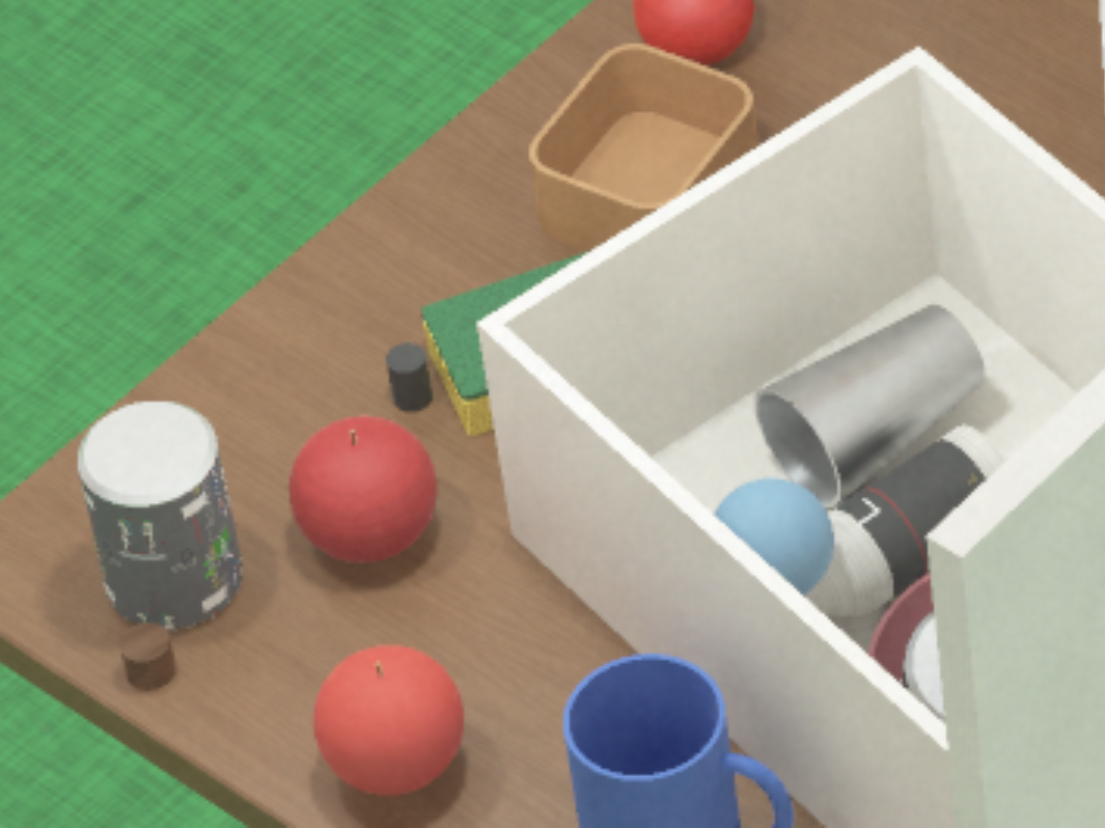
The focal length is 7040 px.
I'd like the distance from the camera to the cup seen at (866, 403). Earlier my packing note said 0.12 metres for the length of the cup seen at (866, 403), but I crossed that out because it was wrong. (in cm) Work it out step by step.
True size ≈ 12.5 cm
Edge pixels: (775, 459), (978, 357)
Apparent size = sqrt((978 - 775)^2 + (459 - 357)^2) = 227 px
Depth = focal length * true size / apparent size = 7040 * 12.5 / 227 = 387.7 cm
